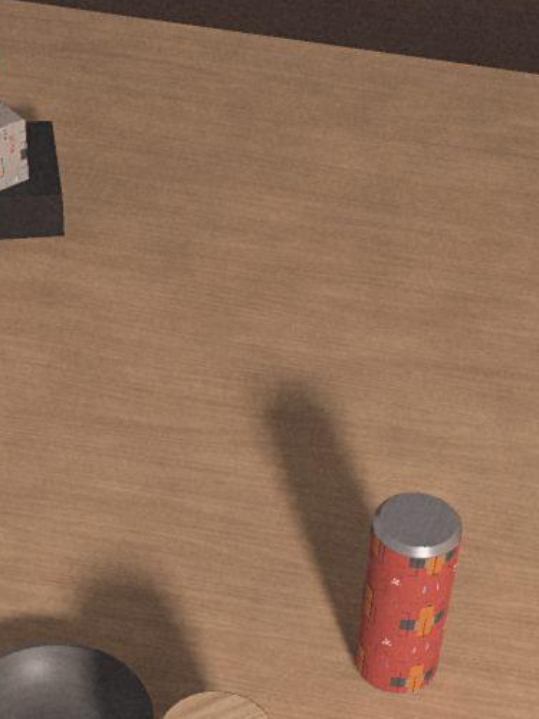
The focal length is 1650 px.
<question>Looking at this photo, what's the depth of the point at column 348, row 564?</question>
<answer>111.3 cm</answer>
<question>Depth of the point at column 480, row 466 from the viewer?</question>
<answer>119.3 cm</answer>
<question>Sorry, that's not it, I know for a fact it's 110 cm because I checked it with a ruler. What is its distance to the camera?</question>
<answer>110 cm</answer>
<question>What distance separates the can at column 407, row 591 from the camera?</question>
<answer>88.8 cm</answer>
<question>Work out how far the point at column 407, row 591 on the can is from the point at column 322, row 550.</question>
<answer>15.2 cm</answer>
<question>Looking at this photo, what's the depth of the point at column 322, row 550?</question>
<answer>103.5 cm</answer>
